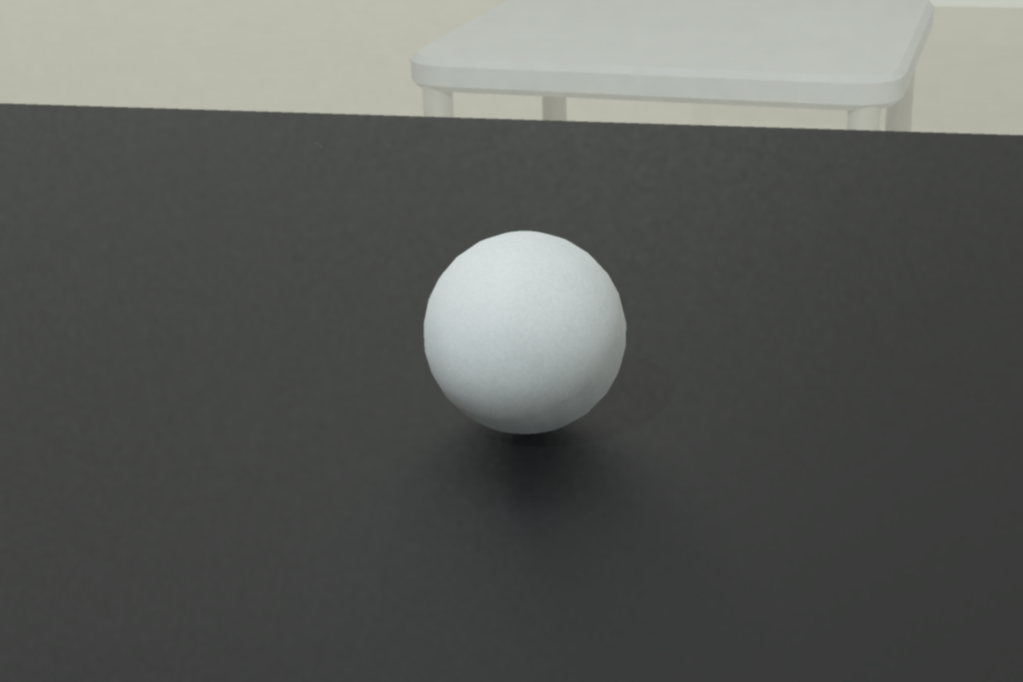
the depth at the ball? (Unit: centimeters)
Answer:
about 33.2 cm
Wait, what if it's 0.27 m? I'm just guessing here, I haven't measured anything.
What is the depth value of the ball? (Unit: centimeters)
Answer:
about 33.2 cm
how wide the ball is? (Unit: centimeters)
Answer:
about 4.2 cm
